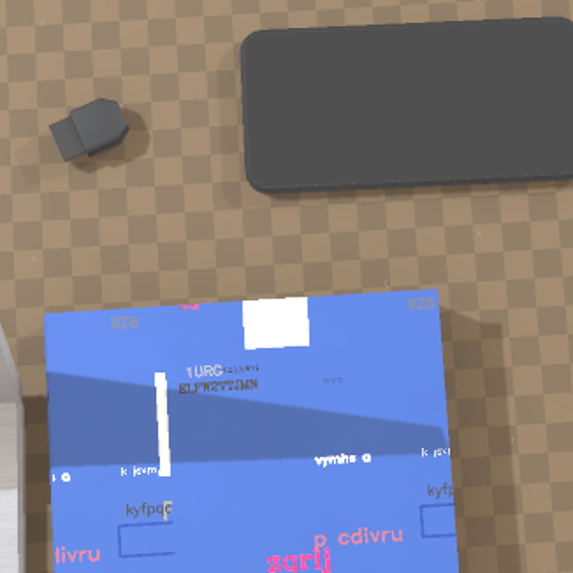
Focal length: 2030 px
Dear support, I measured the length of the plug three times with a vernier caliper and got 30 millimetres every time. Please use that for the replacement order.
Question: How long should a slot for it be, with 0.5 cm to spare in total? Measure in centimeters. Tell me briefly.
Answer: That comes to 3.5 cm.

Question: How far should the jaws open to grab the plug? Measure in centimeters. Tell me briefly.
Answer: The width across the plug works out to 2 cm.

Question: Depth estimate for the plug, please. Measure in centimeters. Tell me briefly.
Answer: The depth of the plug is 84.5 cm.

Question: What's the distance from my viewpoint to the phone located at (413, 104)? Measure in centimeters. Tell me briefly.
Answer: In camera coordinates, the phone located at (413, 104) has a depth of 85.2 cm.

